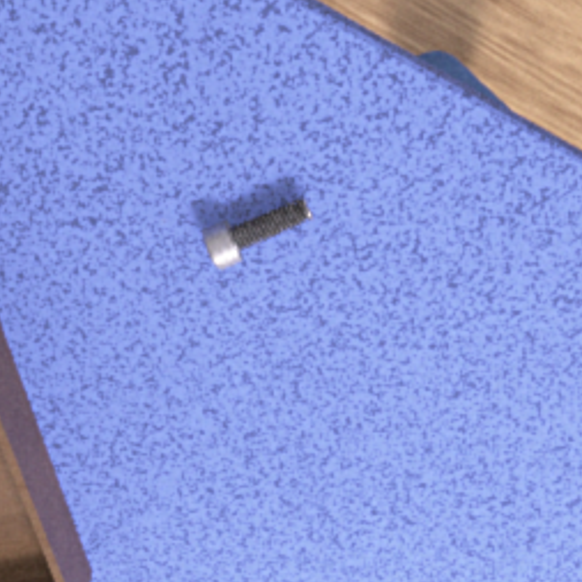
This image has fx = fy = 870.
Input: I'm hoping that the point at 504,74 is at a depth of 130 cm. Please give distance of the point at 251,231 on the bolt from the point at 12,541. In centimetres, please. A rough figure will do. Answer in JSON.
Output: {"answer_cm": 22}
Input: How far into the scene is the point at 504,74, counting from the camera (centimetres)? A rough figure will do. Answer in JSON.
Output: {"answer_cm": 114}
